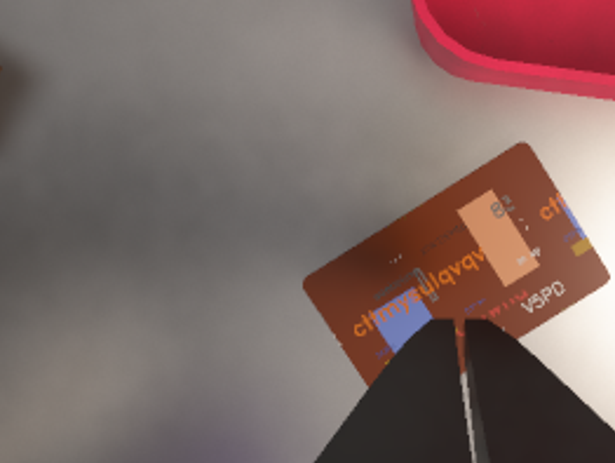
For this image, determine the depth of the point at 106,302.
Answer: 210 millimeters
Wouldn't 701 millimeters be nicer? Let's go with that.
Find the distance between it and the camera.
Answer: 210 millimeters
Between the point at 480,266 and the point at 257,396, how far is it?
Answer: 84 millimeters
